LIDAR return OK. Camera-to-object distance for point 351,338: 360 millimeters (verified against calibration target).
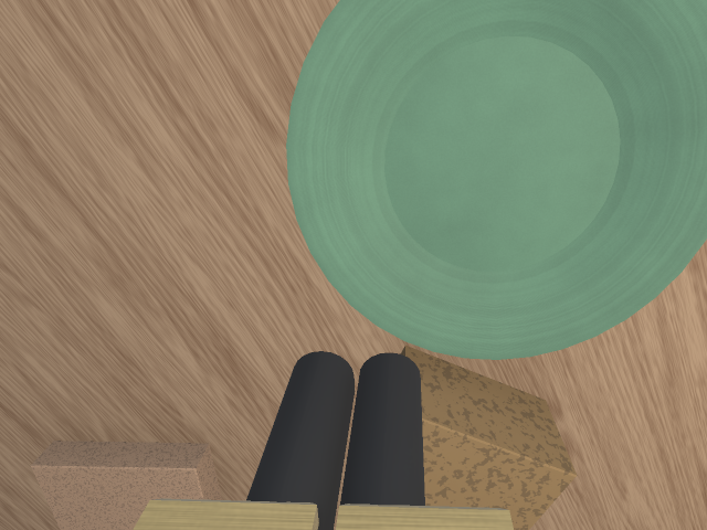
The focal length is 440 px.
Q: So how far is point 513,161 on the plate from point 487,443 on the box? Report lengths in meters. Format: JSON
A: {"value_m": 0.189}
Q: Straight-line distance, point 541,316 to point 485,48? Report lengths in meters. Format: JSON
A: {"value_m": 0.184}
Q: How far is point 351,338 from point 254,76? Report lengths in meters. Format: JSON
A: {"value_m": 0.202}
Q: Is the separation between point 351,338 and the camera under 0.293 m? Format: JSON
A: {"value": false}
